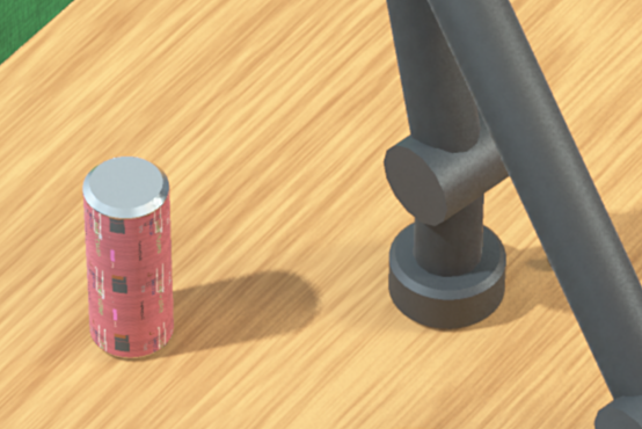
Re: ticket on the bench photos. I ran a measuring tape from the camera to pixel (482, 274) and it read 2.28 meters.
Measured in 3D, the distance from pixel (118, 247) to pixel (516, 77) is 0.22 meters.
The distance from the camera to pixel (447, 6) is 2.13 meters.
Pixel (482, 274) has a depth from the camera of 2.28 meters.
